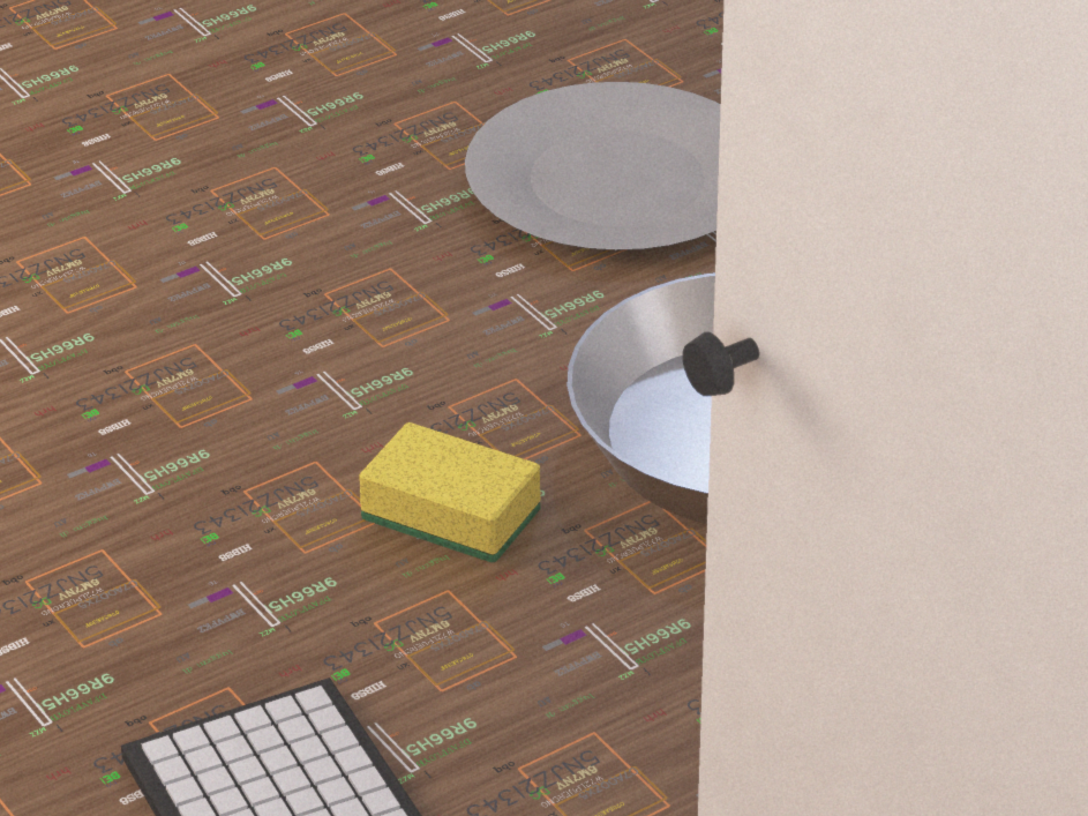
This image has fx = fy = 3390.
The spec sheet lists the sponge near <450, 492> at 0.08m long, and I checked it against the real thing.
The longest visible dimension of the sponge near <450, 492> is 0.08m.
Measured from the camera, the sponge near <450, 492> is 1.56m away.
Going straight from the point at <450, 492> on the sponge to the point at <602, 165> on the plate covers 0.32m.
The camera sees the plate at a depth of 1.82m.
